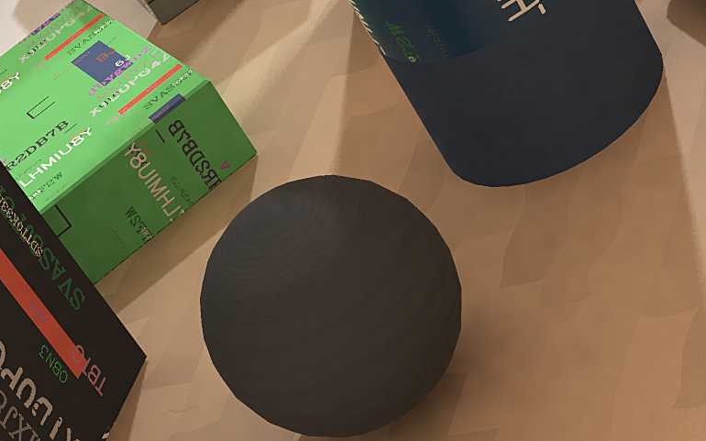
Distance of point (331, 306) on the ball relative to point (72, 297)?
103mm
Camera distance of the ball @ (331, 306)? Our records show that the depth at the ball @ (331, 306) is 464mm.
464mm
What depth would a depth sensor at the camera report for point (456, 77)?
530mm
